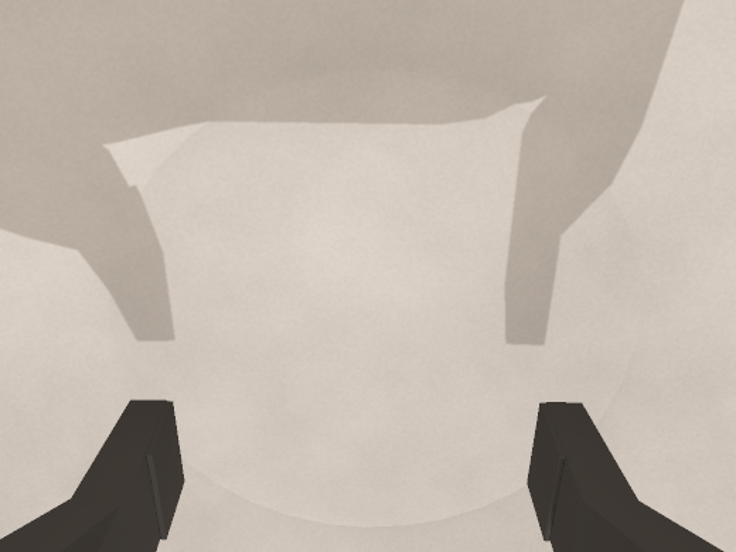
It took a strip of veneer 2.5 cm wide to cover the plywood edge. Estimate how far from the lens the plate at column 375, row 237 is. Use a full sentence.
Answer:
The camera is separated from the plate at column 375, row 237 by 14.1 cm.
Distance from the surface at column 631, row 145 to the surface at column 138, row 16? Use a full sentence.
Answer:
A straight line from the surface at column 138, row 16 to the surface at column 631, row 145 would be 9.2 cm long.
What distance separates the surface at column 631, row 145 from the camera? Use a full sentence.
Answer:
The distance between the lens and the surface at column 631, row 145 is 12.9 cm.
